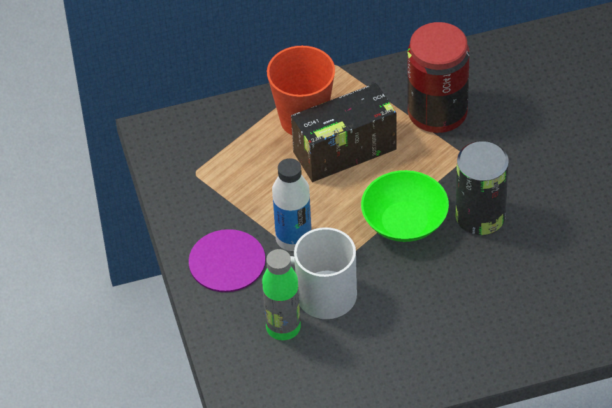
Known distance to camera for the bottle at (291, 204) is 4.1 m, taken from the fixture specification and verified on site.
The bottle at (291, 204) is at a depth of 4.1 m.
